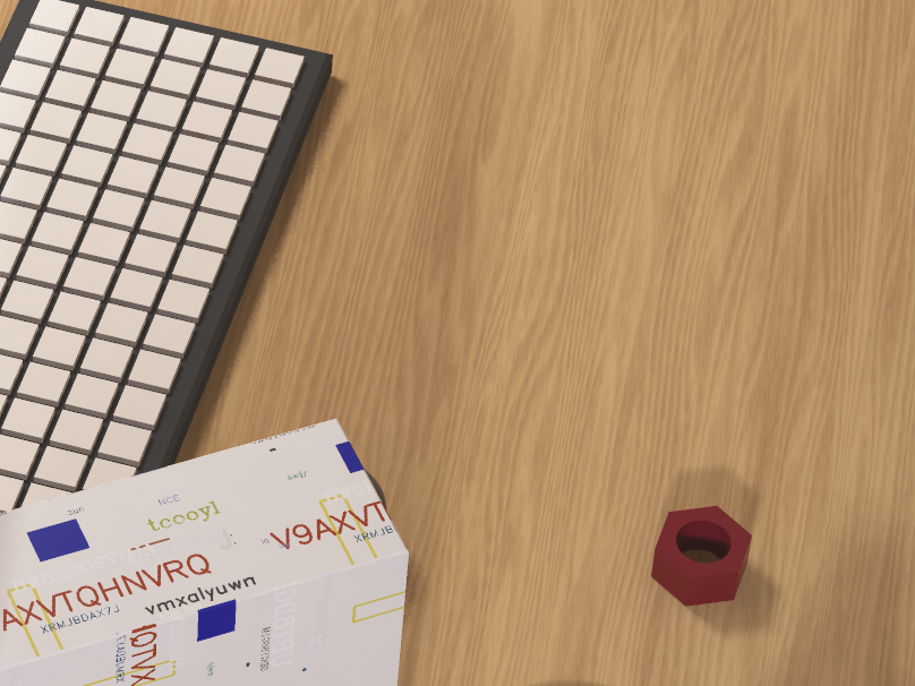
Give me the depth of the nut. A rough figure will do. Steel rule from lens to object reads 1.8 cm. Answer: About 1.8 metres, going by the photo. Is 1.8 cm a typo?
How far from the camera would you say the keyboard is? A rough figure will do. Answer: Looks like 1.9 metres.
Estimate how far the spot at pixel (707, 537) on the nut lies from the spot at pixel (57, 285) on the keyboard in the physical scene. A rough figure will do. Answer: approx 0.3 metres
